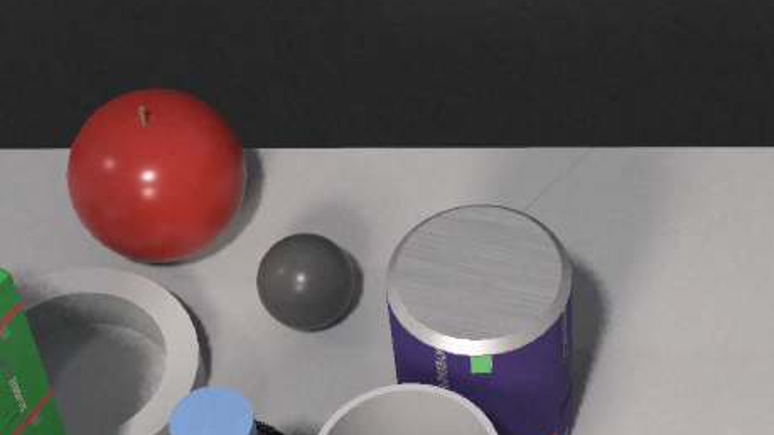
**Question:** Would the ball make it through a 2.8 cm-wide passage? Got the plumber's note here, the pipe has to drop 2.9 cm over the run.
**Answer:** No

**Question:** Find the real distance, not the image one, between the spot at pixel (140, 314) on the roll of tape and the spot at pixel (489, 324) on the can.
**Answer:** 19.6 cm

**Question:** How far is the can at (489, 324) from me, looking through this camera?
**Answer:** 86.8 cm

